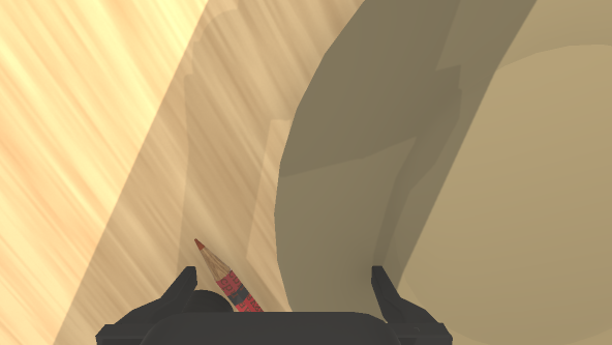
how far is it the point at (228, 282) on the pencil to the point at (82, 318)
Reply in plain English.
It comes to 0.085 m.
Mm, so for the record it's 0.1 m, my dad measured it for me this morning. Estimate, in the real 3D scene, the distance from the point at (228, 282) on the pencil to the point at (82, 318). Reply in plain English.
Based on your figure, 0.1 m.
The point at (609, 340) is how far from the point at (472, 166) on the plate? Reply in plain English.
Straight line: 0.144 m.
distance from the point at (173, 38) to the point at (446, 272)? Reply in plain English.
Straight line: 0.191 m.
